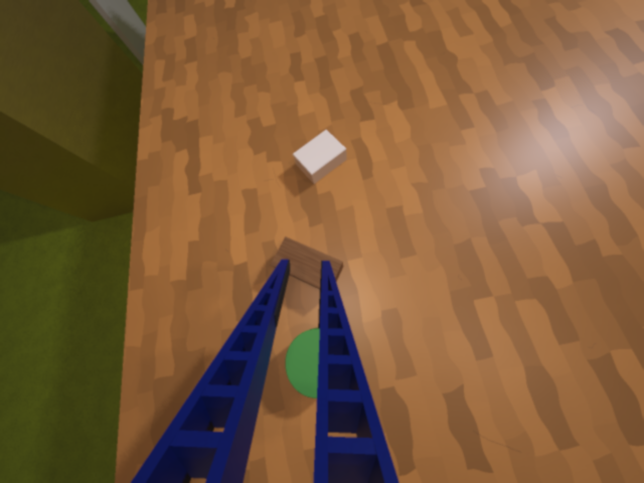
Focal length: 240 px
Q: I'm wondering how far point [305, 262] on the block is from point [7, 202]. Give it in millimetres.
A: 2139 millimetres
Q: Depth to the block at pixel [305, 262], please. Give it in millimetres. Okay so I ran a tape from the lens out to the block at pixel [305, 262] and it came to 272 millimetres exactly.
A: 272 millimetres
